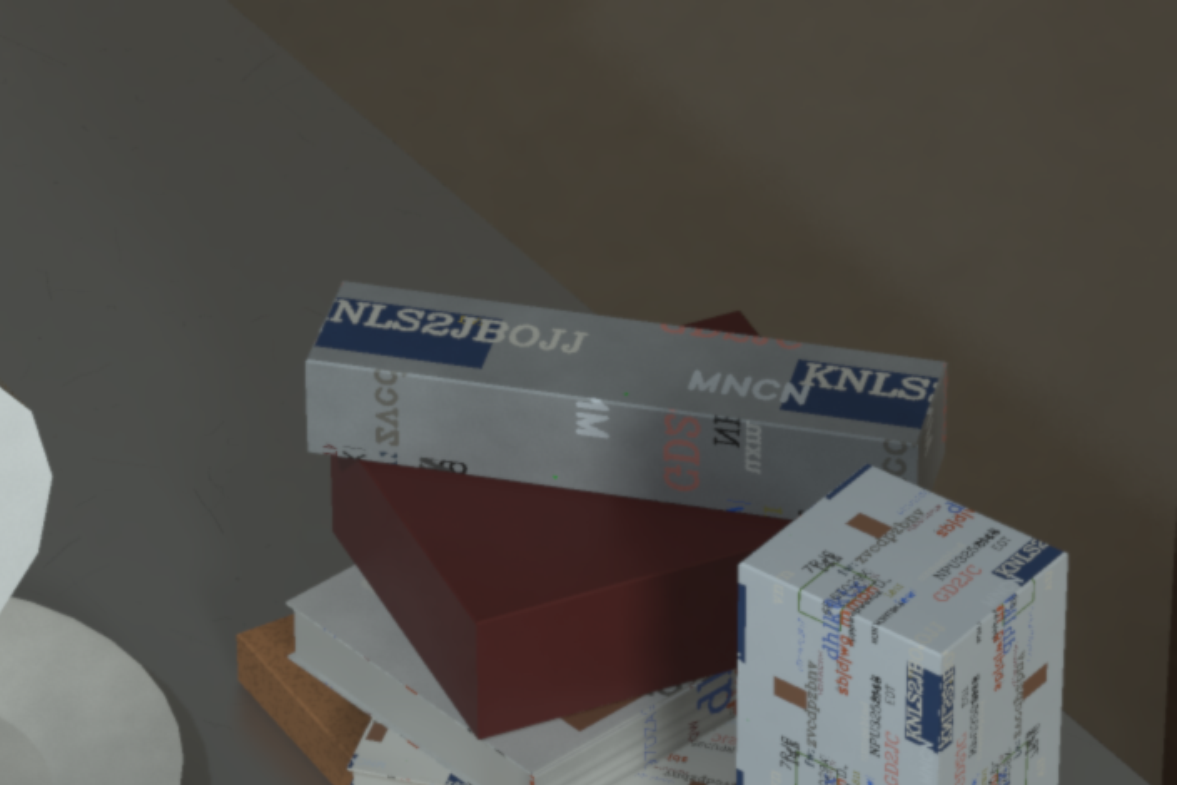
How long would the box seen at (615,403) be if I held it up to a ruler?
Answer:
About 0.7ft.
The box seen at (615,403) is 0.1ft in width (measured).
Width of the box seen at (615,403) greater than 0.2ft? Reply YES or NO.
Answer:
NO
